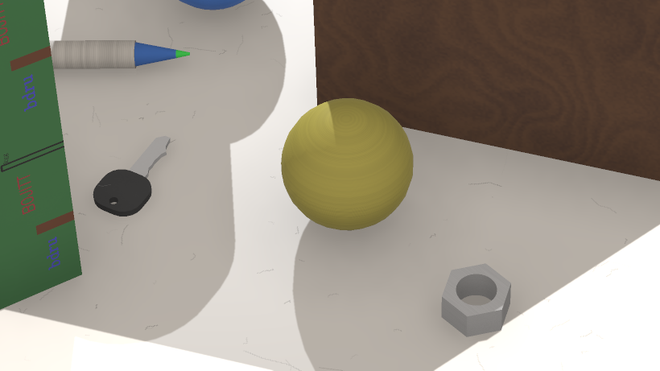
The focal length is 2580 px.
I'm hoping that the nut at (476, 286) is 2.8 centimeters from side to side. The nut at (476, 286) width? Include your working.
Distance ≈ 105.9 cm
Edges: (442, 300), (509, 300)
Size in pixels = 509 - 442 = 67 px
Physical size = distance · size in pixels / focal length = 105.9 · 67 / 2580 = 2.8 cm
